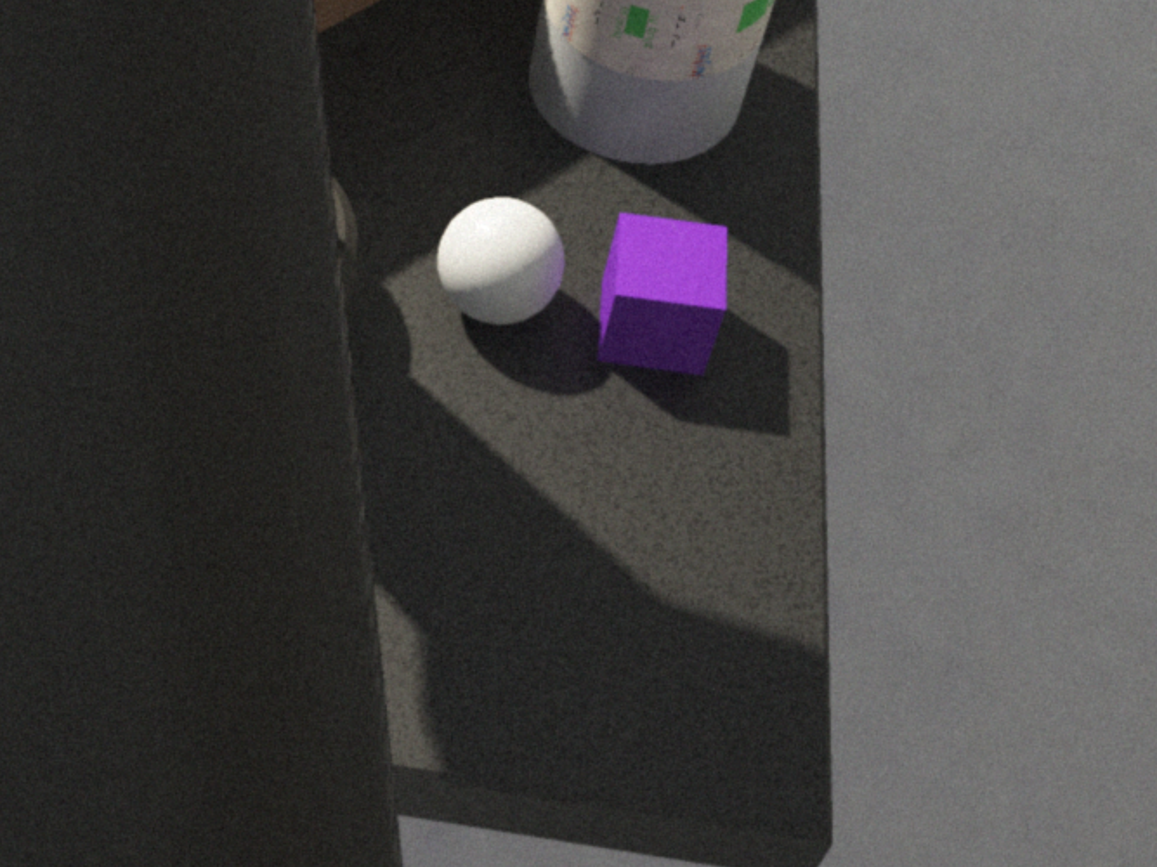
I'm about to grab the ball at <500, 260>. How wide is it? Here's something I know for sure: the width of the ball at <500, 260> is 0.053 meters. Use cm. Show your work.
True span = 5.3 cm (your figure)
So the width is 5.3 cm.
